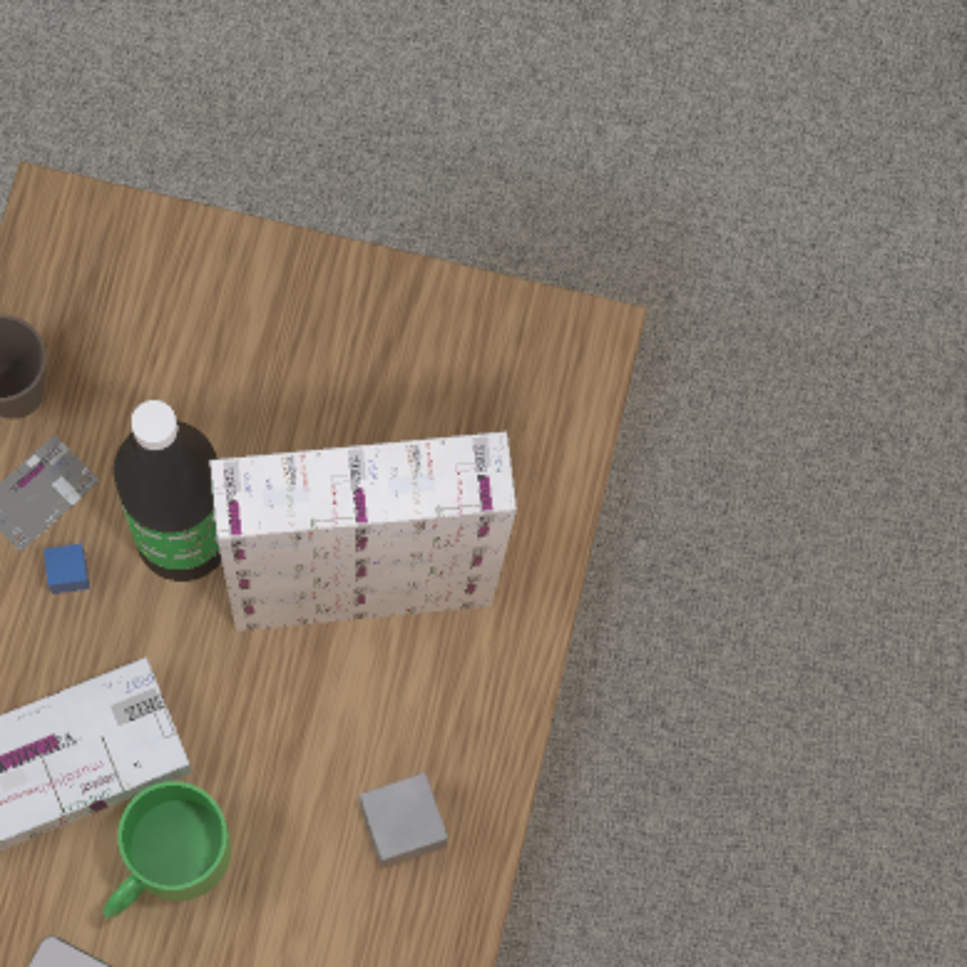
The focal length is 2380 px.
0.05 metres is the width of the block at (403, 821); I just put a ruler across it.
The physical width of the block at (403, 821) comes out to 0.05 metres.
